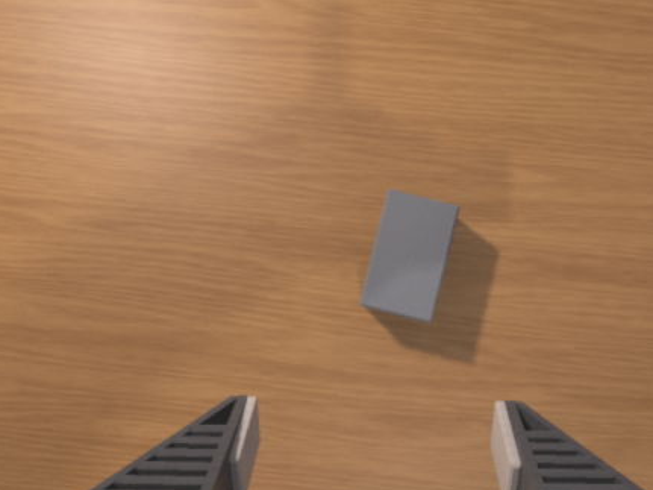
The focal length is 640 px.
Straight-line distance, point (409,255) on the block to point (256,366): 8.9 cm.
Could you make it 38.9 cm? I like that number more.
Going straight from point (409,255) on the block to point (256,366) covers 8.9 cm.
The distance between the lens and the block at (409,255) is 26.5 cm.
